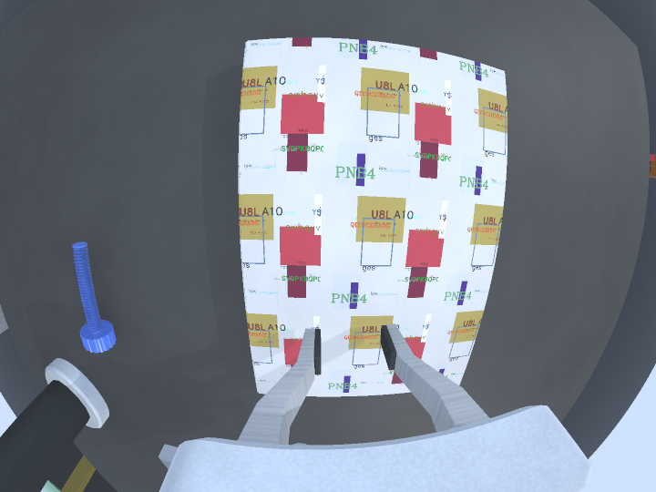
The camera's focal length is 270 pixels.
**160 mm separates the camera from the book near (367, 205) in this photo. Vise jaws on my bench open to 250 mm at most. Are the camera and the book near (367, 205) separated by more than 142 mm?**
Yes

